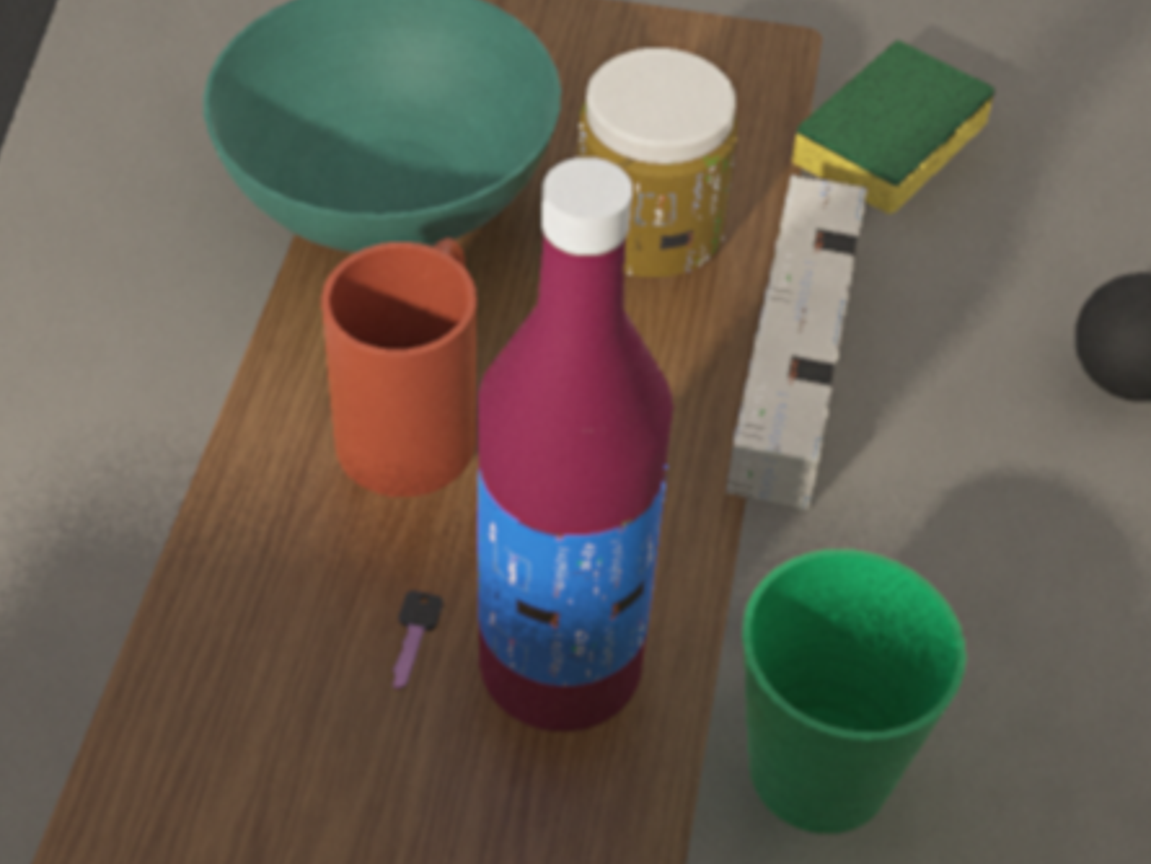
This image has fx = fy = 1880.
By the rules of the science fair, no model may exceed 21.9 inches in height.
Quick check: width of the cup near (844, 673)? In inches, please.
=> Close to 3.3 inches.
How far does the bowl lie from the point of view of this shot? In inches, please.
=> 43.7 inches.
